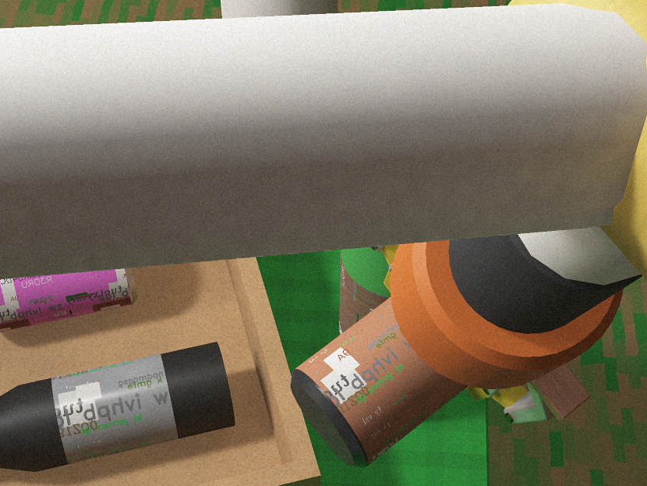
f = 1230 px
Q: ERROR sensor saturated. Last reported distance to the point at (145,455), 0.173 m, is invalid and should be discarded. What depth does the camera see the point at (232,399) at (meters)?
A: 0.889
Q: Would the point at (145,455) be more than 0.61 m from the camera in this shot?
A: Yes
